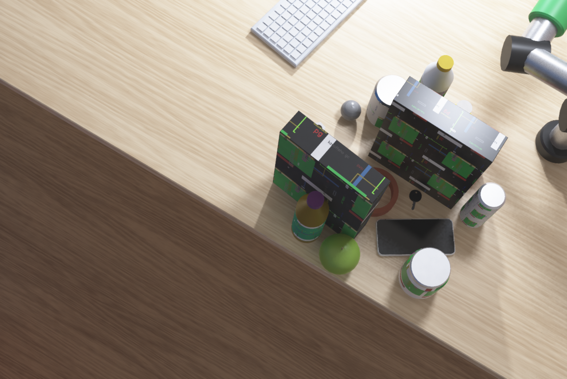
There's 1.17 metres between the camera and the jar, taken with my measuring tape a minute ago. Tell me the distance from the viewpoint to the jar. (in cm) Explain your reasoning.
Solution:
Depth = 117.0 cm (as stated)
No estimate is needed, so the answer is 117.0 cm.
